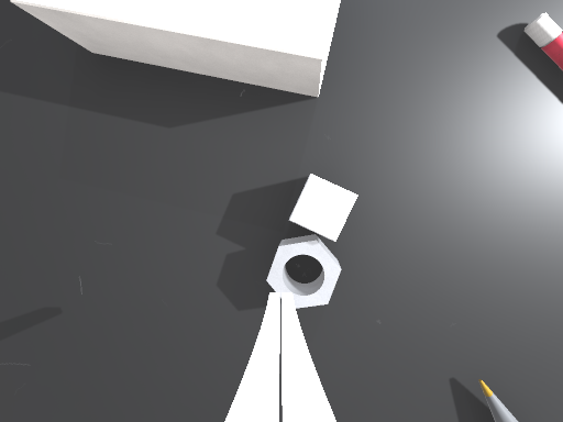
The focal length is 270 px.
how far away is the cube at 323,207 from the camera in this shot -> ~0.145 m
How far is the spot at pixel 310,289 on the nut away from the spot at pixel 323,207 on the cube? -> ~0.055 m
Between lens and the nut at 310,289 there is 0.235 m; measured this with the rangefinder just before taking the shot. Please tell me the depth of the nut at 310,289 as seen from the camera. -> 0.235 m
